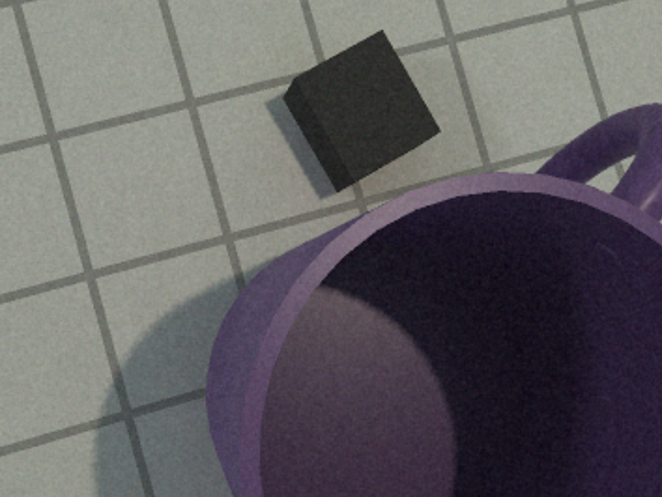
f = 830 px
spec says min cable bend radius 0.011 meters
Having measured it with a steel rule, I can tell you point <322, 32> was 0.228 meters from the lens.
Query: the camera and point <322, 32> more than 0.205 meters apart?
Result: yes
